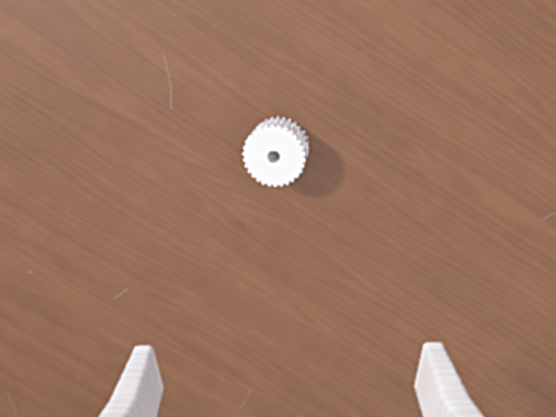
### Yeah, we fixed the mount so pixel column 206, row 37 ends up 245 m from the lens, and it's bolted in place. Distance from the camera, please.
245 m can't be right. It looks like about 245 mm.

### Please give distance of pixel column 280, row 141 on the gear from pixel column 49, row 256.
191 mm

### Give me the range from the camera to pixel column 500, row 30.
223 mm

